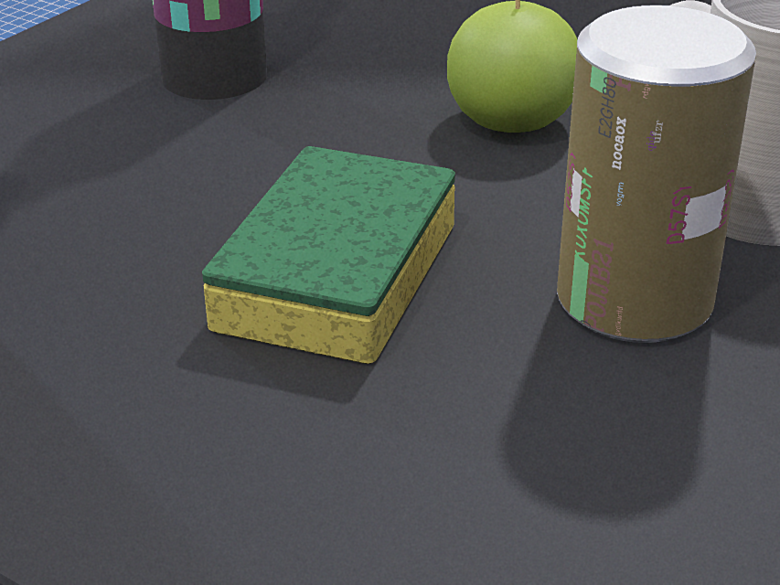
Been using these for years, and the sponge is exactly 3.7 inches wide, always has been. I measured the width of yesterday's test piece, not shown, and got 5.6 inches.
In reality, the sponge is 3.7 inches wide.
